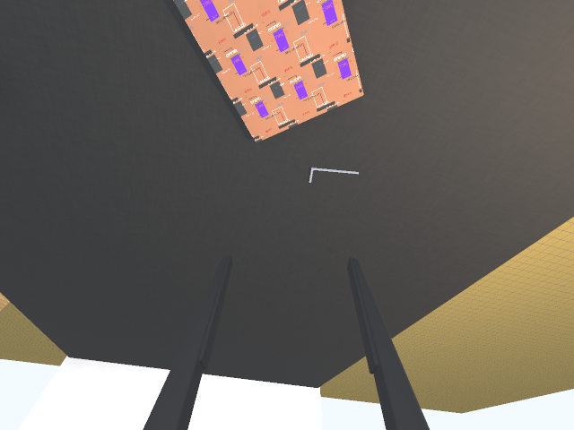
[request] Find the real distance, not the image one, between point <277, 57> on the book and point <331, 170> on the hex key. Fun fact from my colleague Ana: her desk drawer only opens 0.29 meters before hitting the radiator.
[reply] Approximately 0.16 meters
